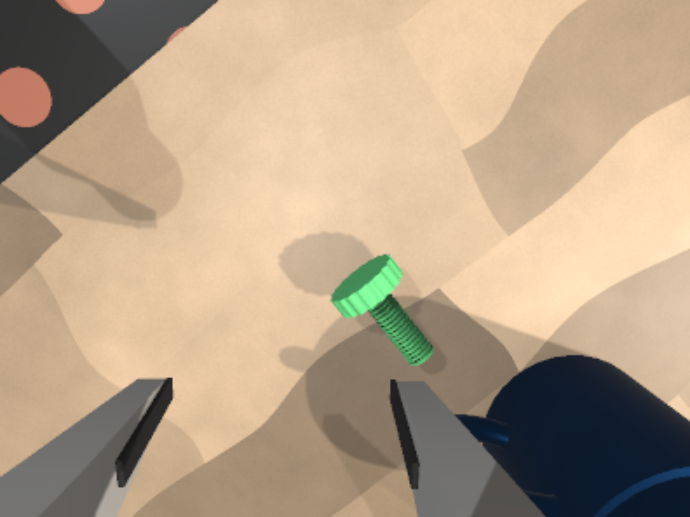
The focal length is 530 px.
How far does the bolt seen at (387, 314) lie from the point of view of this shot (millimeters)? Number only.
205

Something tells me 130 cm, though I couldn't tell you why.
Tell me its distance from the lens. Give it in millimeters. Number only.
205

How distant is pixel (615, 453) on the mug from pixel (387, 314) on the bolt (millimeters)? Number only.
87

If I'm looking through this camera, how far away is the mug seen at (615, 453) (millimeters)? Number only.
168

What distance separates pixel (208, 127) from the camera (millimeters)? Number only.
205

